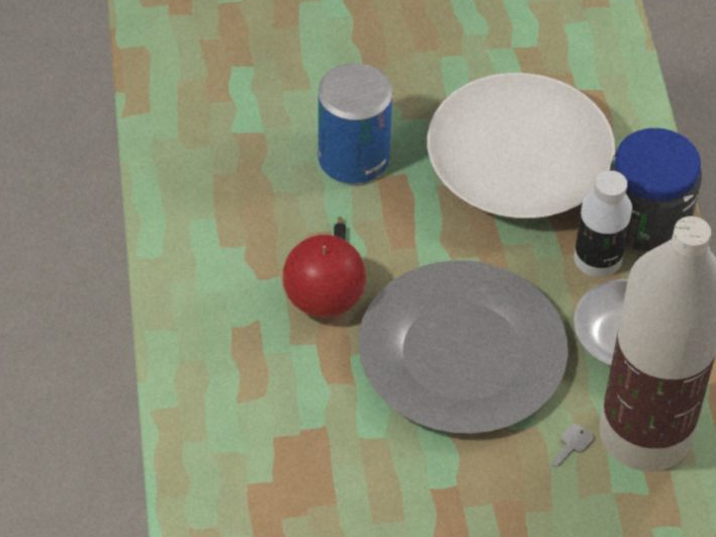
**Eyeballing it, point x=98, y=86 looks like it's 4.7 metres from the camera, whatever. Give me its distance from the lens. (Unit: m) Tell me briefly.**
Looks like 3.39 metres.

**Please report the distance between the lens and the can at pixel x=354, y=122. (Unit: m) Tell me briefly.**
I'd say 2.14 metres.

